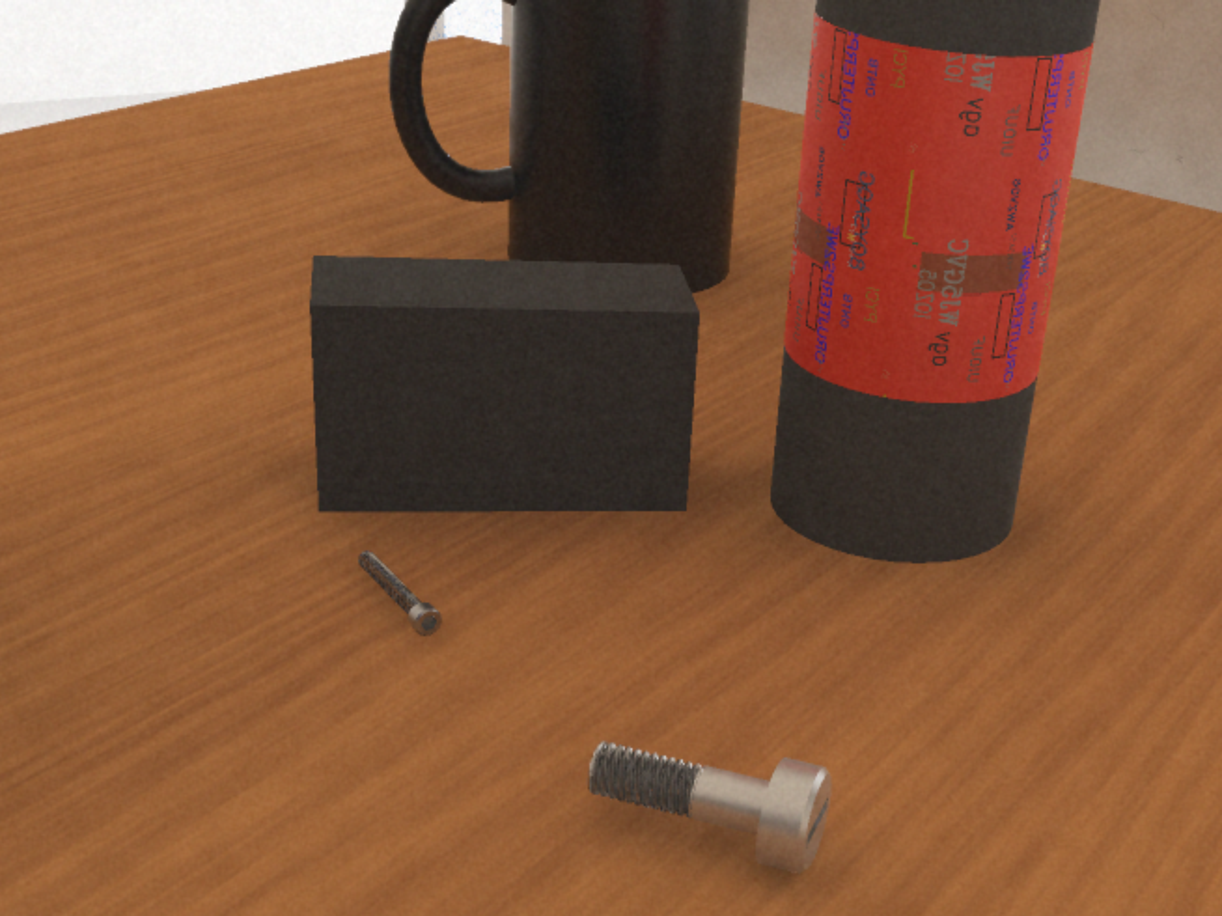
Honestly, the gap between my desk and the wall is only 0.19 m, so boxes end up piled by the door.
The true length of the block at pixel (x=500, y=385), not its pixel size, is 0.09 m.
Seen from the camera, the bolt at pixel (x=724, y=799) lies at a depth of 0.32 m.
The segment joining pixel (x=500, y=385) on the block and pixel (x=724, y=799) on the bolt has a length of 0.14 m.
